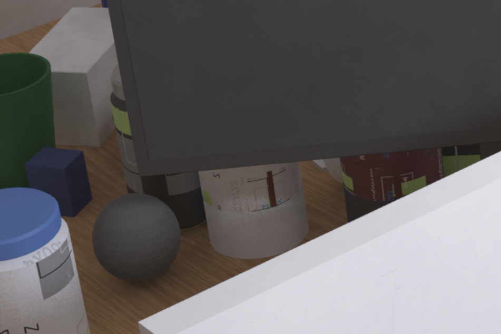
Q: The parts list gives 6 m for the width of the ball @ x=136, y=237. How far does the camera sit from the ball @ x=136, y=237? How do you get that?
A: 6 m can't be right, so I'll go by the picture.
Actual span ≈ 6.4 cm
Endpoints: (105, 268), (167, 206)
Apparent span = √((167 − 105)² + (268 − 206)²) = 88 px
Focal length ≈ 1860 px
Depth = focal length × actual span / apparent span = 1860 × 6.4 / 88 = 135.3 cm
